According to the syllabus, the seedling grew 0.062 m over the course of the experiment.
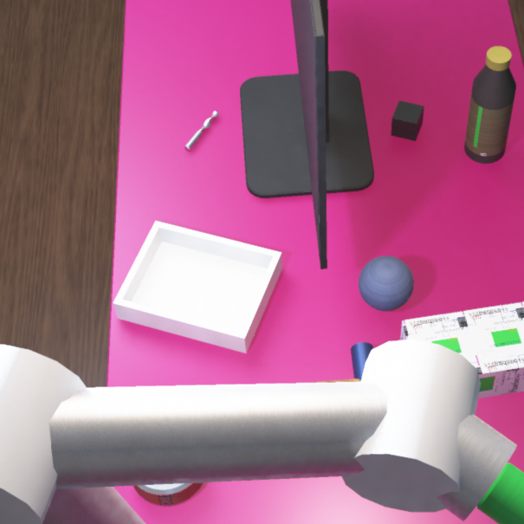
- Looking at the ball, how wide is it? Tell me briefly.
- 0.06 m
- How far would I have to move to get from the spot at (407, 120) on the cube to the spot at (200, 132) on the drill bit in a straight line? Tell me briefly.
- Looks like 0.28 m.
